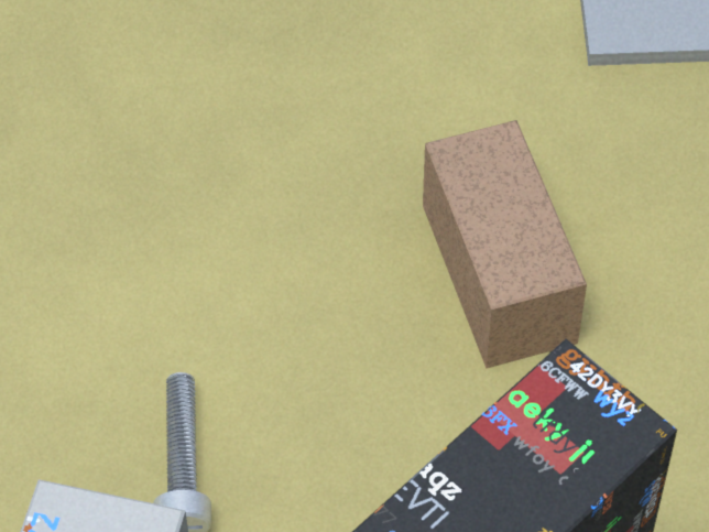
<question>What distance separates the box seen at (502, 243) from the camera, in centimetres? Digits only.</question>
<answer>79.2</answer>
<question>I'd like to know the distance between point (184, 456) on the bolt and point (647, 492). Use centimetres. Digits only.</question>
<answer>21.2</answer>
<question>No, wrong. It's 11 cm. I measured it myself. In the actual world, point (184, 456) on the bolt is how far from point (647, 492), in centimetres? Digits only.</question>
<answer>11</answer>
